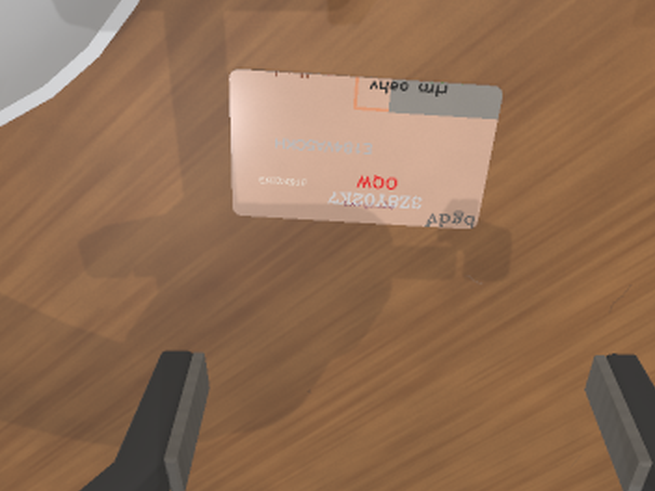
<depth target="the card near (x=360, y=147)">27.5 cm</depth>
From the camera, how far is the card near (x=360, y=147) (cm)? 27.5 cm
